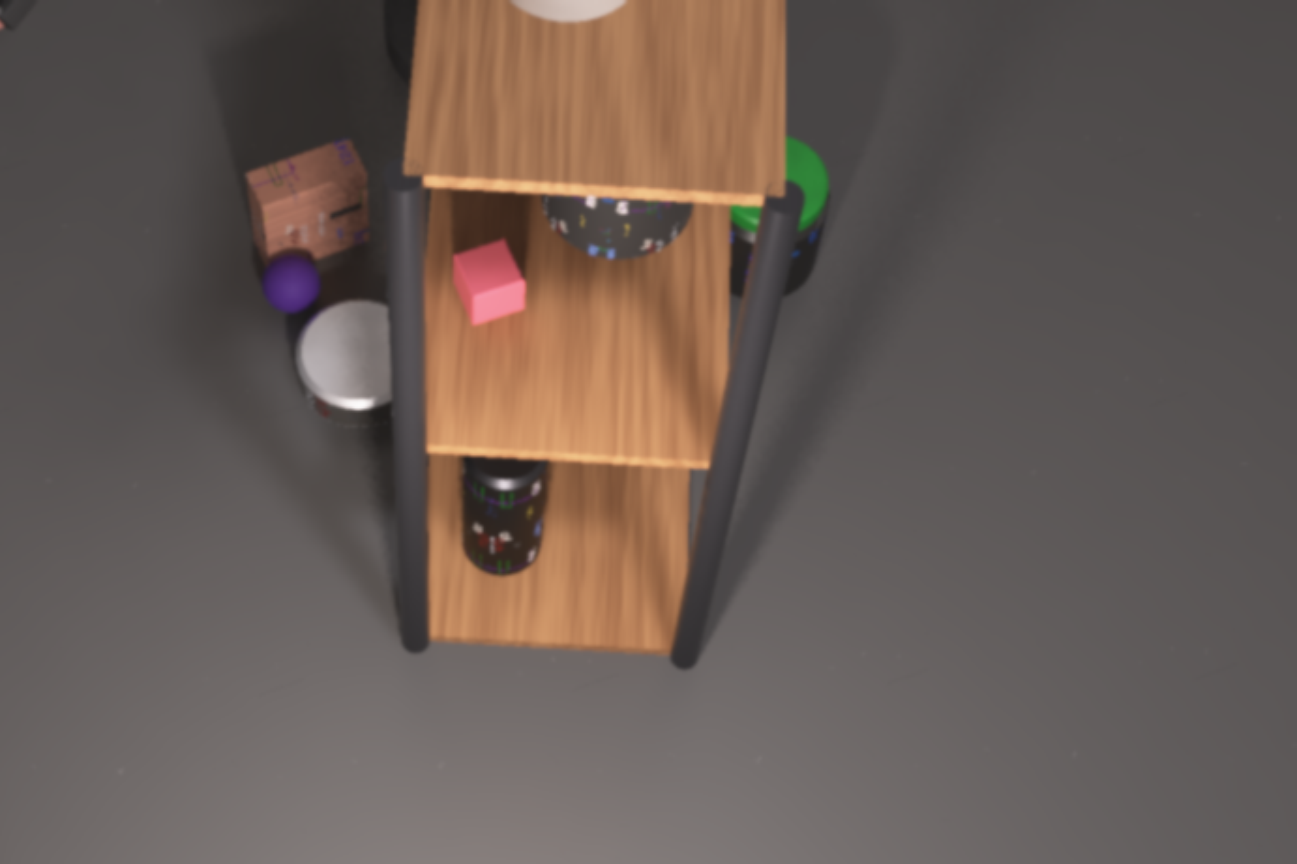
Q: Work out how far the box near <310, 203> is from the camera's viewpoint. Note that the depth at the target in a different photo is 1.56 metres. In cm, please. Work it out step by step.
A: Physical size: about 8.2 cm
Endpoints: (253, 226), (366, 186)
Size in the image = sqrt((366 - 253)^2 + (226 - 186)^2) = 120 px
Focal length: about 2480 px
Depth = focal length * physical size / size in the image = 2480 * 8.2 / 120 = 169.5 cm
